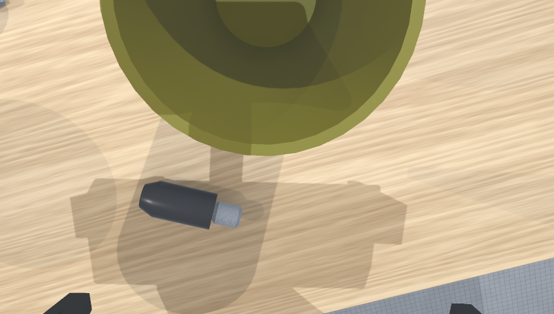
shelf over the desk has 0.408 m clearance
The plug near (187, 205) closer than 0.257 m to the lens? yep
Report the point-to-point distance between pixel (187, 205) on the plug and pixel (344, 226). 0.084 m
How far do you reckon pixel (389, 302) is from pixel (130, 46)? 1.442 m
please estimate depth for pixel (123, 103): 0.216 m
